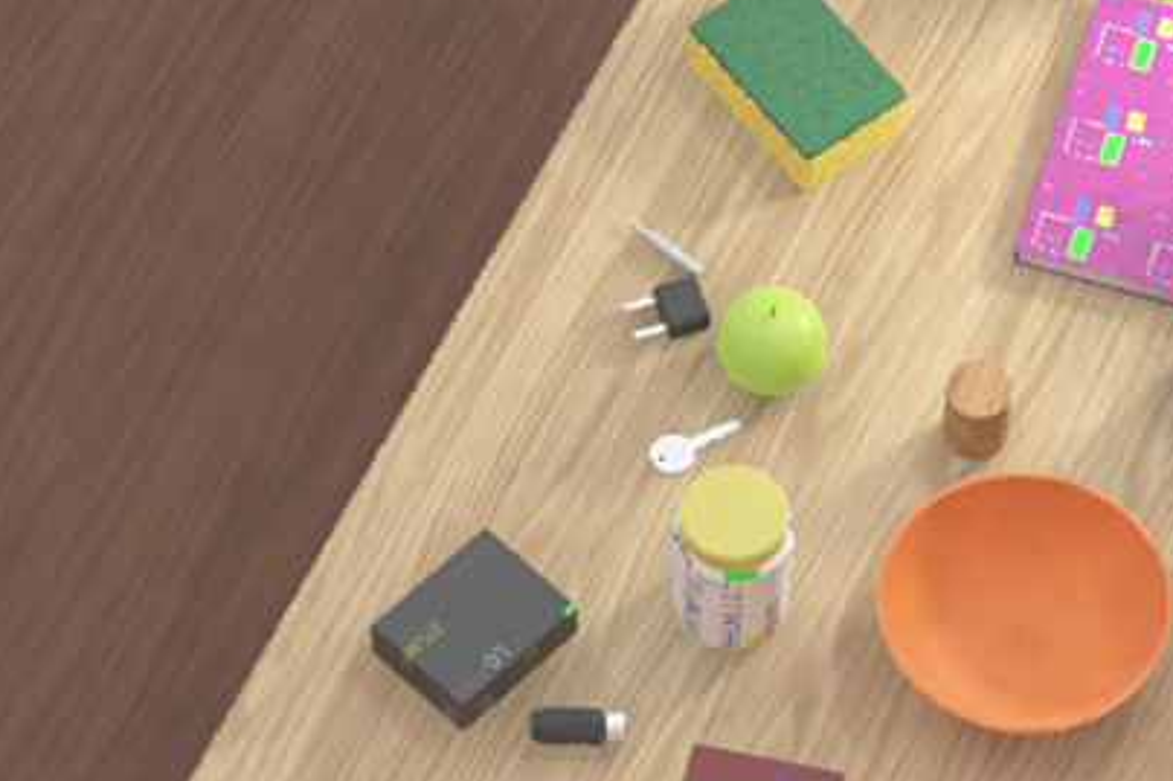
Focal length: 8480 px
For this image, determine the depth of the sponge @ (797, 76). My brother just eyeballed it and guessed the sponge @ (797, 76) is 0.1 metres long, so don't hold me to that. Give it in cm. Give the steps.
Physical size ≈ 11.9 cm
Edges: (730, 1), (866, 152)
Size in the image = √((866 − 730)² + (152 − 1)²) = 203 px
Distance from the camera = focal length × physical size / size in the image = 8480 × 11.9 / 203 = 497.1 cm
